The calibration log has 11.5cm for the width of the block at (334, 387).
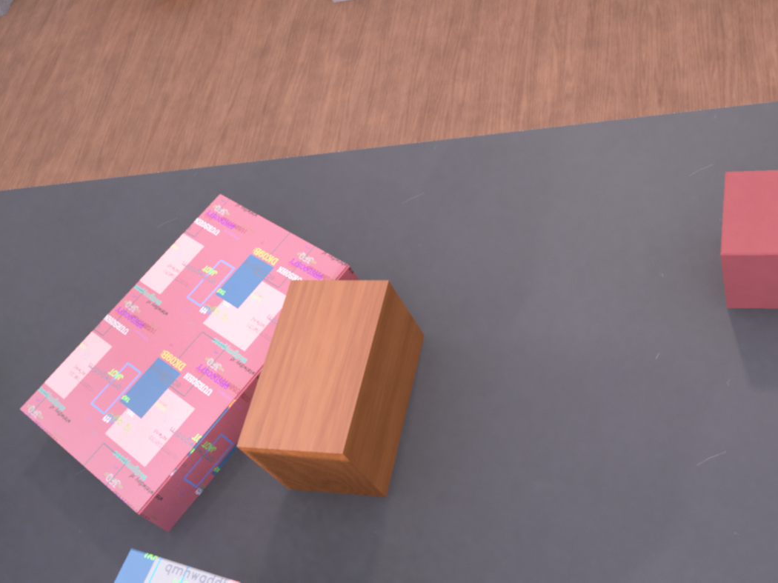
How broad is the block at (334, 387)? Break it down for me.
True size = 11.5 cm, as given
No estimate is needed, so the answer is 11.5 cm.
